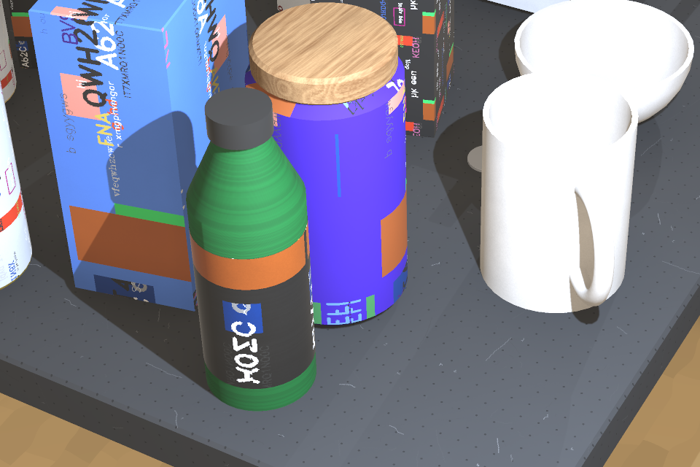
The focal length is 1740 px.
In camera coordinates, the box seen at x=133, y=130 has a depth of 844 millimeters.
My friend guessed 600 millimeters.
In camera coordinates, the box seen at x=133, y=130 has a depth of 844 millimeters.
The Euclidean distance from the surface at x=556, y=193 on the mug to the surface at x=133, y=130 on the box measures 208 millimeters.
